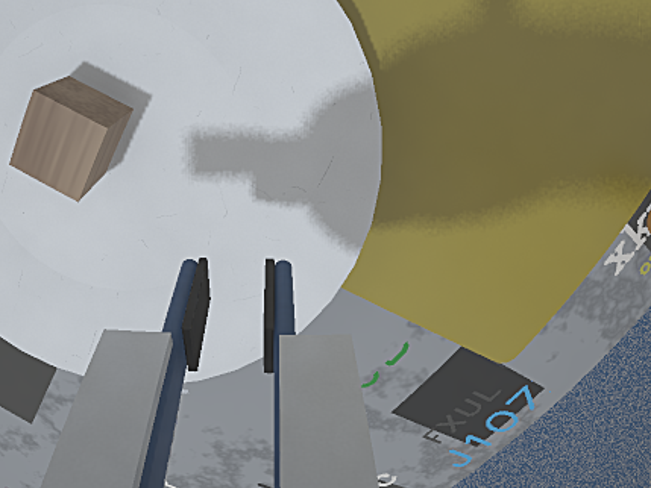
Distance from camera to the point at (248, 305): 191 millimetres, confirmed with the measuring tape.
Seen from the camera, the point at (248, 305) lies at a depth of 191 millimetres.
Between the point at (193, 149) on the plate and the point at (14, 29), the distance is 84 millimetres.
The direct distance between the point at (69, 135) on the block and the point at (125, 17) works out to 47 millimetres.
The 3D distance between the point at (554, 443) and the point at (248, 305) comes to 2081 millimetres.
